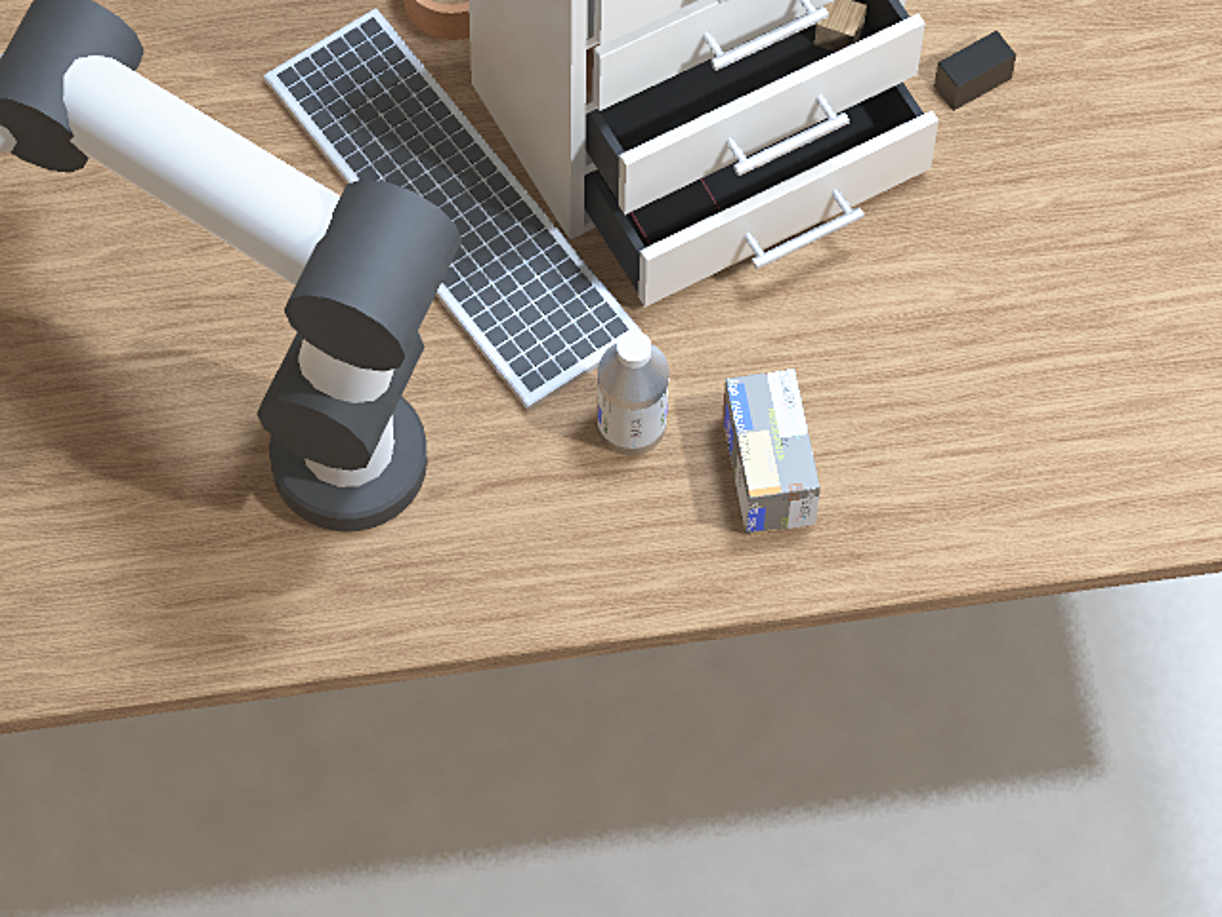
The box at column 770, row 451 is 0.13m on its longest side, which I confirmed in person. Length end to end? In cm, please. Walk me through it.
Real size = 13.0 cm, as given
There's nothing to calculate: the length is 13.0 cm.
